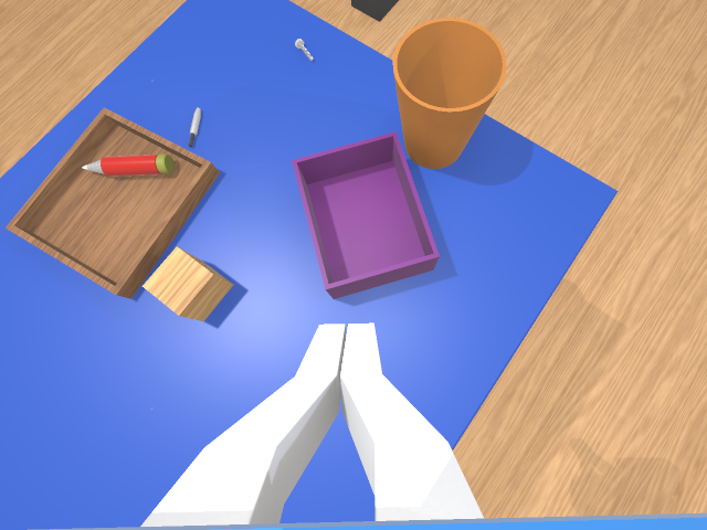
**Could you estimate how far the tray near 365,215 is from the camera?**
359 millimetres

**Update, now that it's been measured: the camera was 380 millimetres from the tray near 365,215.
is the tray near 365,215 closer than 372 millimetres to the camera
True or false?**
false

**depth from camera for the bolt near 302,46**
435 millimetres

